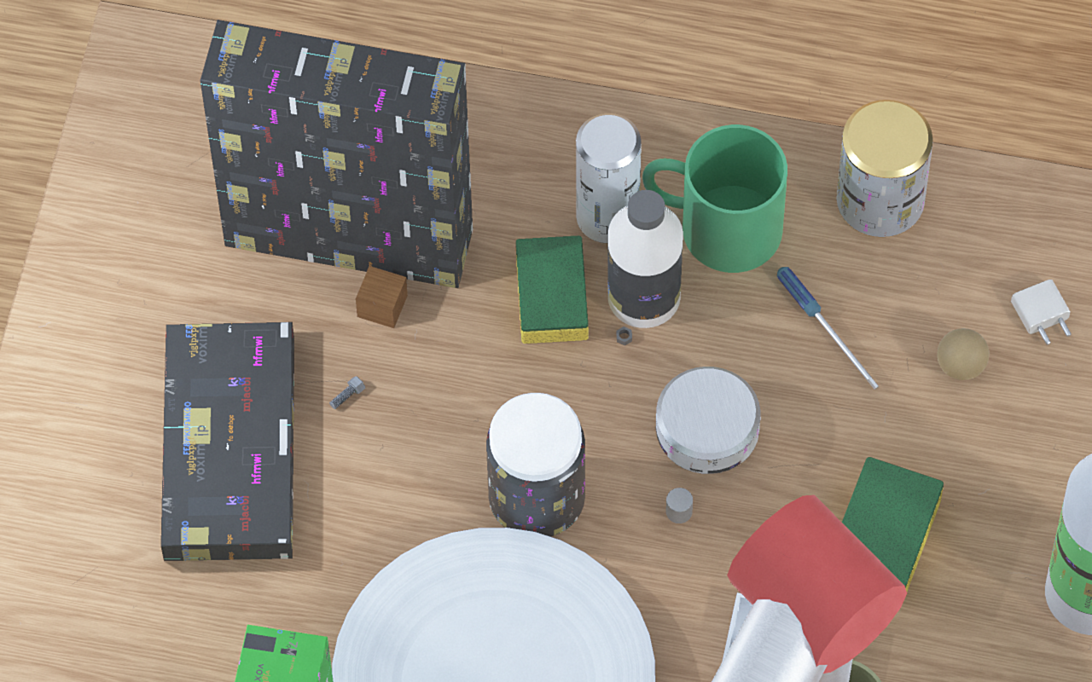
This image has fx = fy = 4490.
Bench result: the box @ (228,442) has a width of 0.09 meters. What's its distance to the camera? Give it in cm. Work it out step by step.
Physical span: about 9.0 cm (from the question)
Edge pixels: (163, 441), (293, 442)
Span in pixels = sqrt((293 - 163)^2 + (442 - 441)^2) = 130 px
Distance from the camera = focal length * physical span / span in pixels = 4490 * 9.0 / 130 = 310.8 cm
